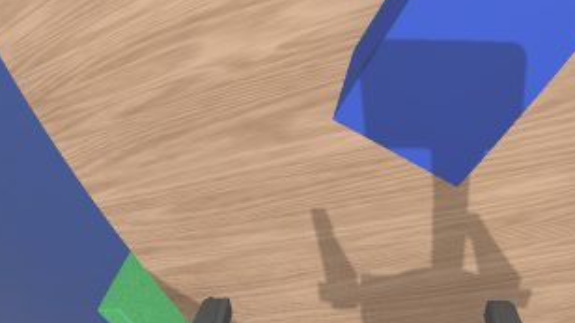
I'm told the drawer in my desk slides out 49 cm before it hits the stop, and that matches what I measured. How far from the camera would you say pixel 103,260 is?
Pixel 103,260 sits 140 cm from the camera.
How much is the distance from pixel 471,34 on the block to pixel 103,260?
From pixel 471,34 on the block to pixel 103,260 it is 145.7 cm.
